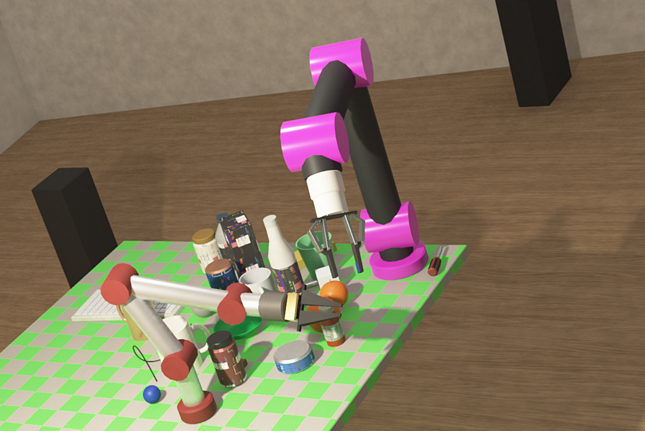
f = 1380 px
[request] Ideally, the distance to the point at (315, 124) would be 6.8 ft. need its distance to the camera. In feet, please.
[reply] 9.1 ft
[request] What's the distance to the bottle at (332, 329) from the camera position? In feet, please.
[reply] 9.8 ft
